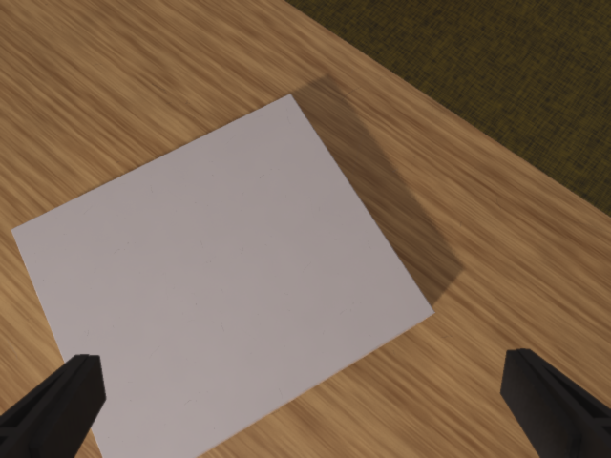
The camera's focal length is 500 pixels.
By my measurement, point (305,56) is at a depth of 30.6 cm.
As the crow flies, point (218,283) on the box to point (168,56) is 16.4 cm.
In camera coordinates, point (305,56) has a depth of 30.6 cm.
